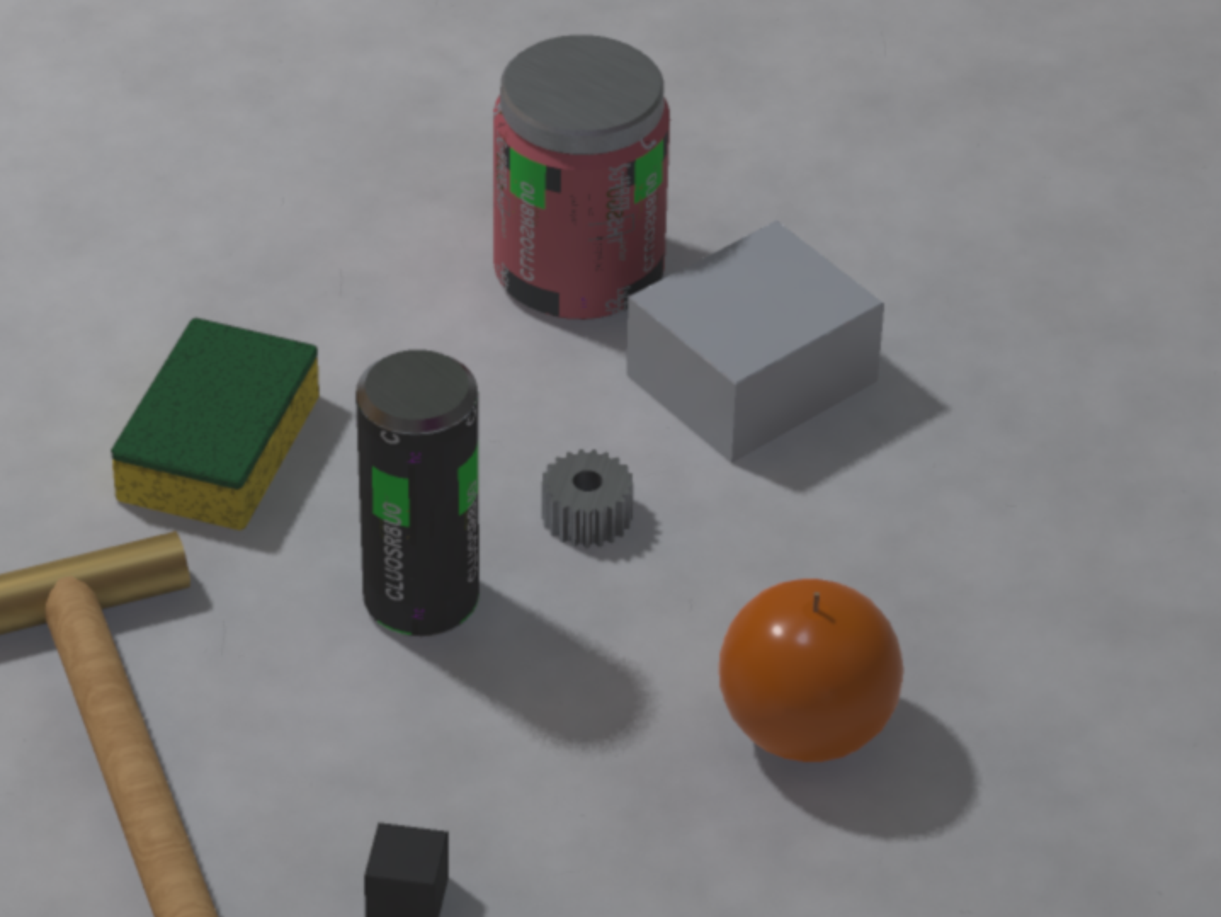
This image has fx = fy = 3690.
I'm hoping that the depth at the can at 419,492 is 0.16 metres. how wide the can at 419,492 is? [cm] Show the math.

Depth ≈ 161.7 cm
Opposite edges: (359, 494), (478, 491)
Size in pixels = sqrt((478 - 359)^2 + (494 - 491)^2) = 119 px
Actual size = depth * size in pixels / focal length = 161.7 * 119 / 3690 = 5.2 cm
